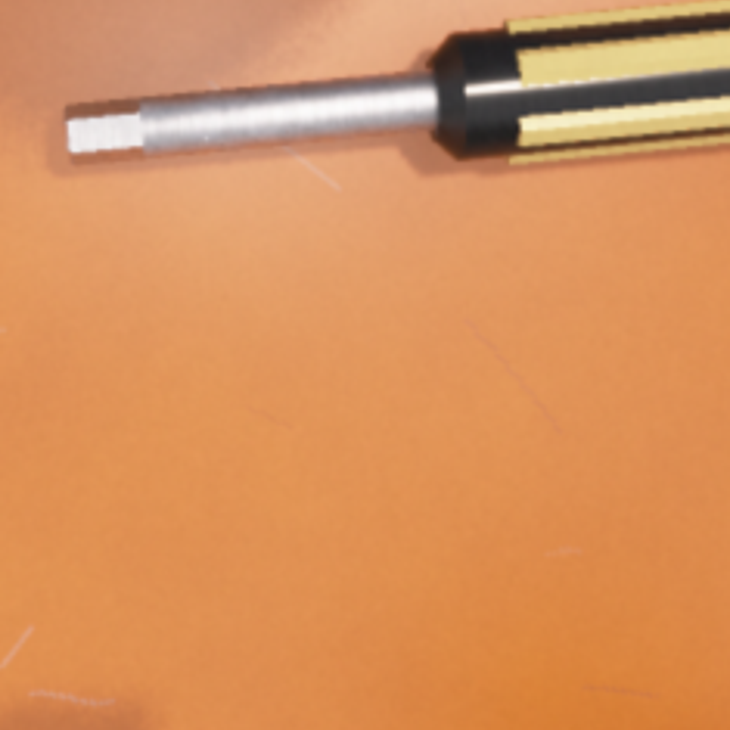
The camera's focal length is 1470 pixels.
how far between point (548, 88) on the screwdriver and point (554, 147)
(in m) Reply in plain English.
approx 0.009 m
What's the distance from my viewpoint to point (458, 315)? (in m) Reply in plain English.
0.218 m or so.
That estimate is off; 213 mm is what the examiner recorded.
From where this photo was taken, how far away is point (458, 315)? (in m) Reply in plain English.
0.213 m, going by the figure you gave.
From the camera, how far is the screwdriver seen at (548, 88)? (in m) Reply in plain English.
0.191 m from the camera.
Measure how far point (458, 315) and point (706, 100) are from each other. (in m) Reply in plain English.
Straight line: 0.043 m.
